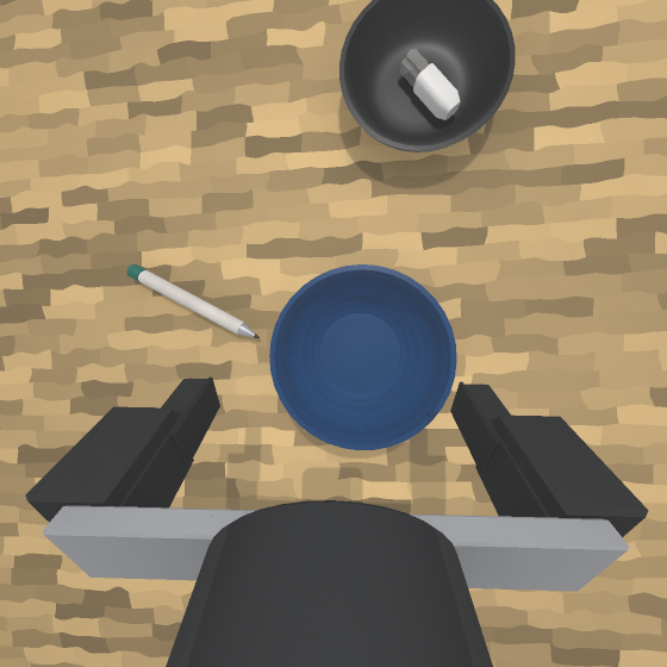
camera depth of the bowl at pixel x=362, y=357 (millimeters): 182
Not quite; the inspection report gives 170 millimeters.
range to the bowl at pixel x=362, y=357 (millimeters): 170
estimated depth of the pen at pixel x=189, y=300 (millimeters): 173
